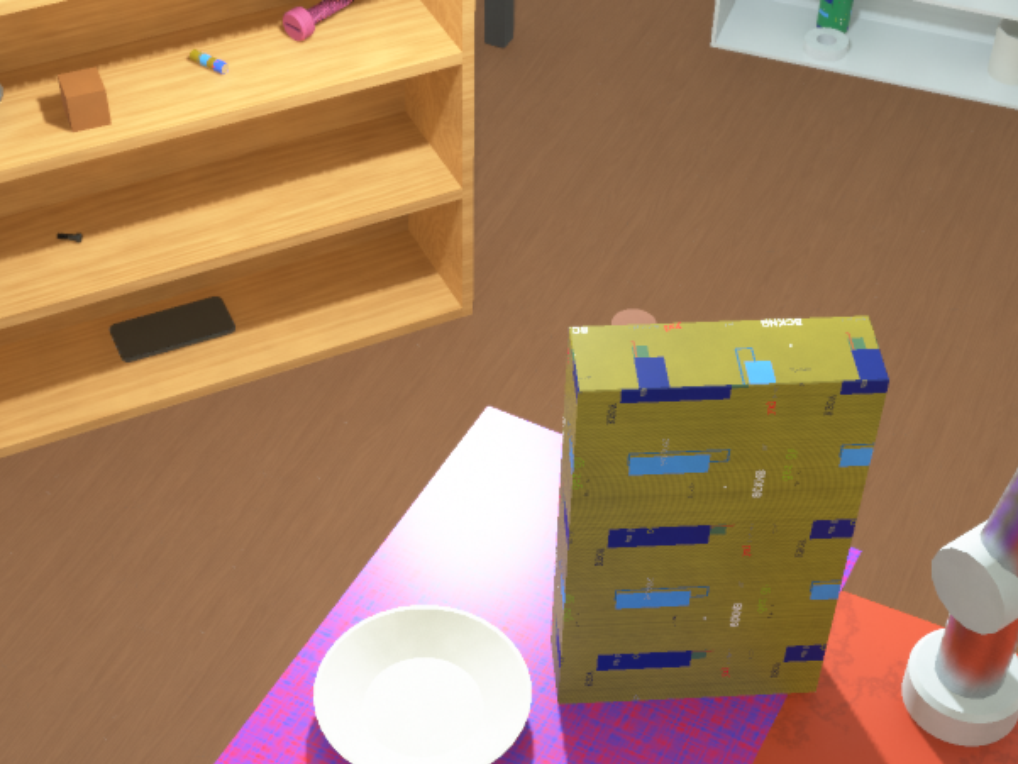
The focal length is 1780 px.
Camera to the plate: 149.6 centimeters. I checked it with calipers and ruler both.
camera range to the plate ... 149.6 centimeters
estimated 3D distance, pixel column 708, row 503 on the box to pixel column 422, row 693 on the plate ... 32.4 centimeters
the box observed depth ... 132.6 centimeters
